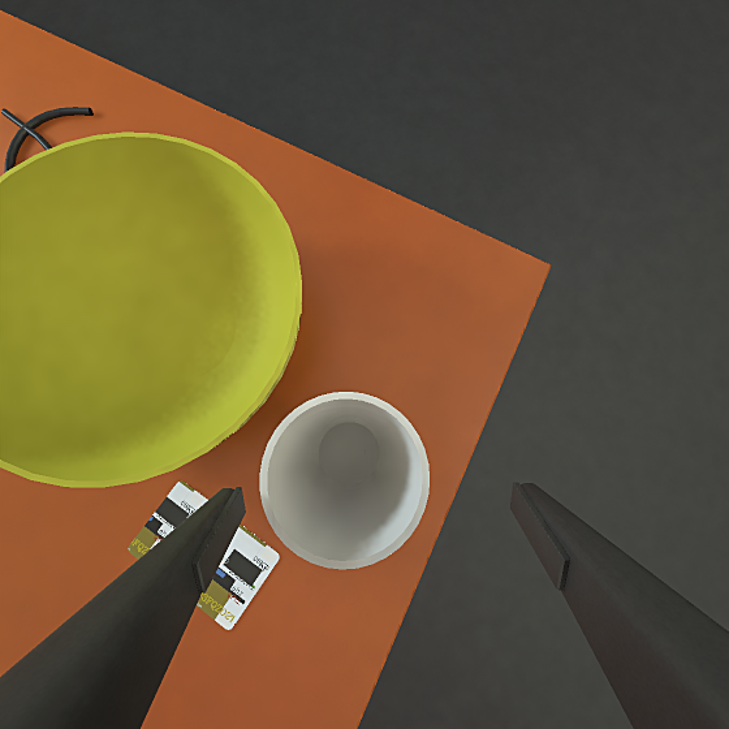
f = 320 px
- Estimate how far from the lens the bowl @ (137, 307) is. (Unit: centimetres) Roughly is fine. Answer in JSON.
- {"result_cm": 24}
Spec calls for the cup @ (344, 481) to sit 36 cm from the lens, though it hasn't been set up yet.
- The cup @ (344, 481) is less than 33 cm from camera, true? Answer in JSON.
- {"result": true}
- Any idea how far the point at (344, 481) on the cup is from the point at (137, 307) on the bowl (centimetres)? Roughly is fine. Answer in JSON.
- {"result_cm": 20}
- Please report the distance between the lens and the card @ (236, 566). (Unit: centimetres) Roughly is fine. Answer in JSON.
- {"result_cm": 21}
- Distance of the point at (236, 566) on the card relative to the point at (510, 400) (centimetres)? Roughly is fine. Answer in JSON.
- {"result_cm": 81}
